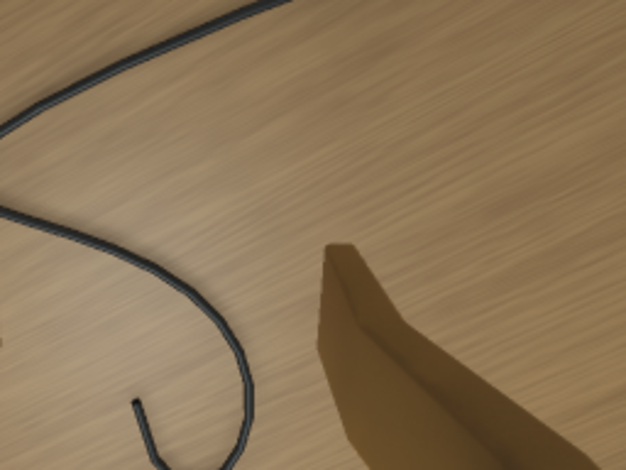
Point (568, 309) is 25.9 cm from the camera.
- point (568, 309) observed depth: 25.9 cm
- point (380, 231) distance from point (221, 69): 6.7 cm
